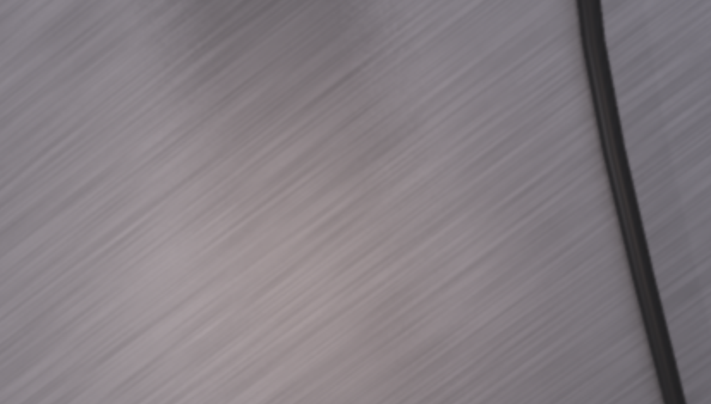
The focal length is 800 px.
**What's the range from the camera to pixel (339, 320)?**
20 cm.

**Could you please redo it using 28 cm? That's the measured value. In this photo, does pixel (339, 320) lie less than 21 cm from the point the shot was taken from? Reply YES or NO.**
NO.

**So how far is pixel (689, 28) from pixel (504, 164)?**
8 cm.

